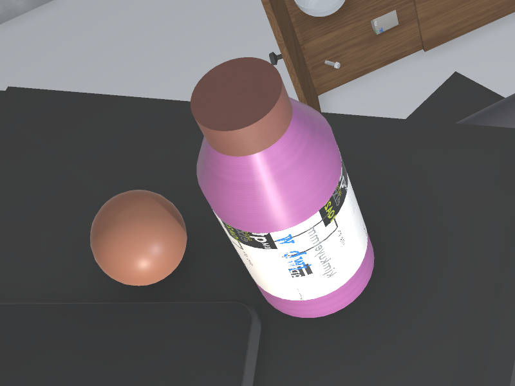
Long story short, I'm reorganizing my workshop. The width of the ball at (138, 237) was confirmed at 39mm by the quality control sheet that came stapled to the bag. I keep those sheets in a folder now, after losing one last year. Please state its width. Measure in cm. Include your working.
Physical size = 3.9 cm (from the question)
No estimate is needed, so the answer is 3.9 cm.
